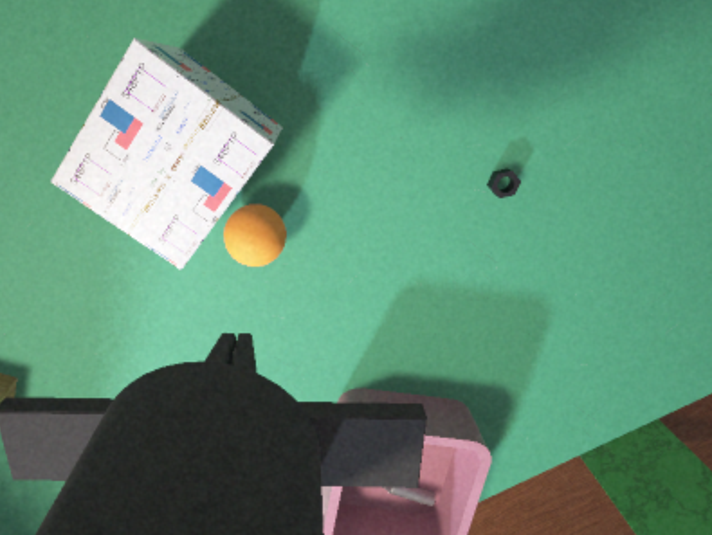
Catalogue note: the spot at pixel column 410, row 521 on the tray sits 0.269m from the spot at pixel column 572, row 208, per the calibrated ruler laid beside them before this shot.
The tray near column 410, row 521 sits 0.392m from the camera.
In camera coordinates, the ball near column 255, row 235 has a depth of 0.258m.
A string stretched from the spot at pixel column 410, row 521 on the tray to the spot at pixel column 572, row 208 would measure 0.269m.
